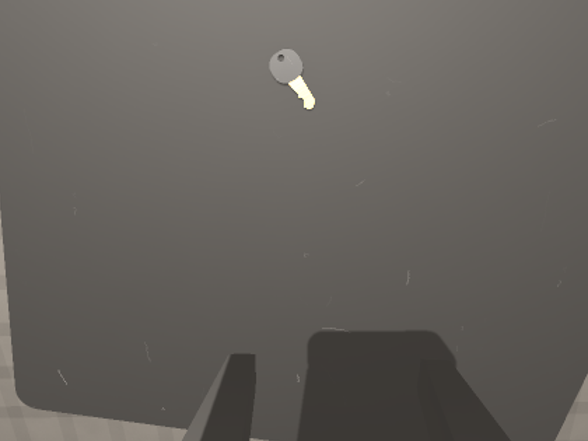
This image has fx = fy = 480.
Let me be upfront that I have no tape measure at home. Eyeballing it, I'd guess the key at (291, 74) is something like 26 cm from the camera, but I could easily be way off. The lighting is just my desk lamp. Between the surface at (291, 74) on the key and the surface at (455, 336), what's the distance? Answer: 22.4 cm.
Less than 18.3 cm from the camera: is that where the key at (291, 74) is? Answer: No.
